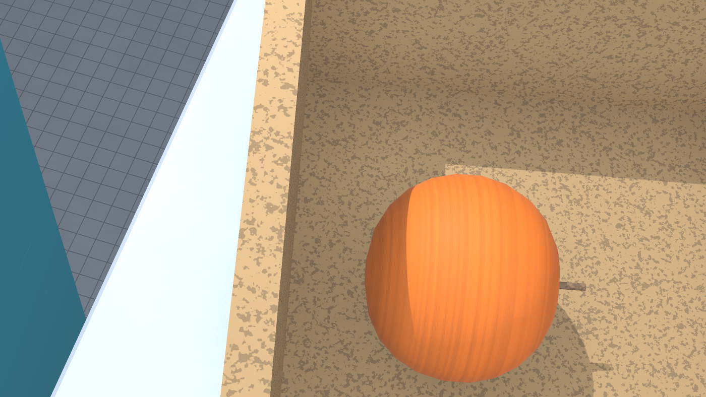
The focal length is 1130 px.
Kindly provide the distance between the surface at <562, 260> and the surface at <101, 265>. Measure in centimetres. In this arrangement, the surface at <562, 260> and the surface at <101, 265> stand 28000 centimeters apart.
That 28000 centimeters doesn't fit this picture. I'd estimate 95 centimeters.
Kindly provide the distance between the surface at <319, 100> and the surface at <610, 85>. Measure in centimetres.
12 centimeters.
